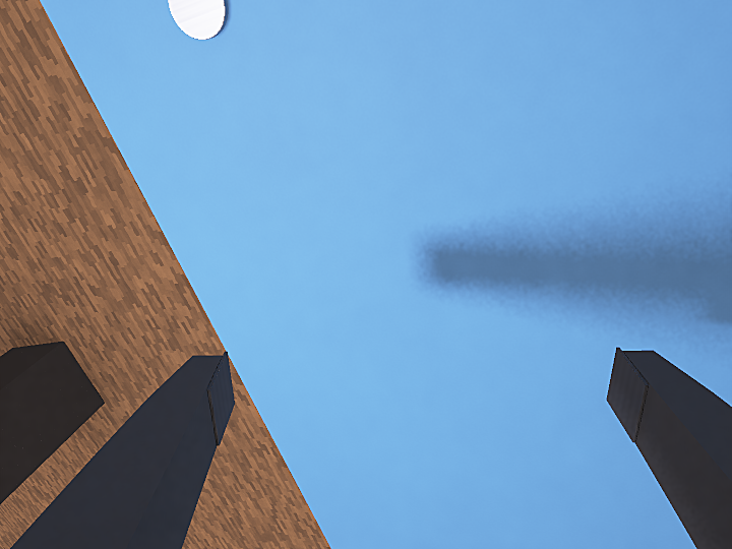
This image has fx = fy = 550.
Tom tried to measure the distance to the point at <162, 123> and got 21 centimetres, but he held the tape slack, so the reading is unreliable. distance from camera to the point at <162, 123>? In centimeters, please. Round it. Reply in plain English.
It's about 19 centimetres away.

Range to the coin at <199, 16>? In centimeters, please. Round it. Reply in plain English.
I'd say 16 centimetres.

